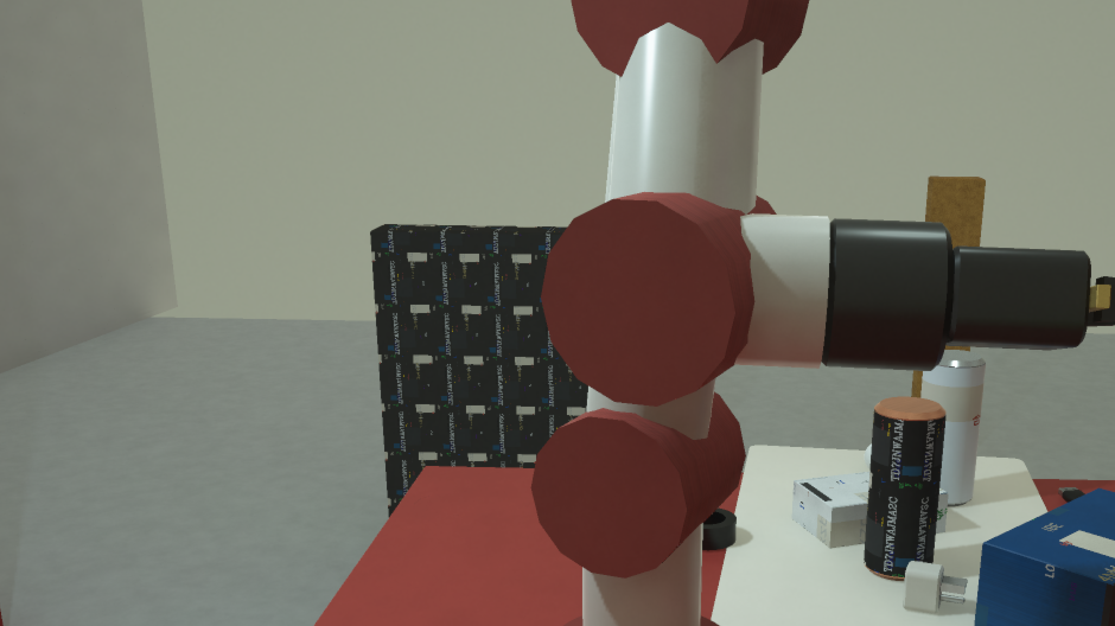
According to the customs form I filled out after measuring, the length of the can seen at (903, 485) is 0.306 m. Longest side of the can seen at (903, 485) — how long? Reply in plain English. The overall length of the can seen at (903, 485) works out to 0.306 m.
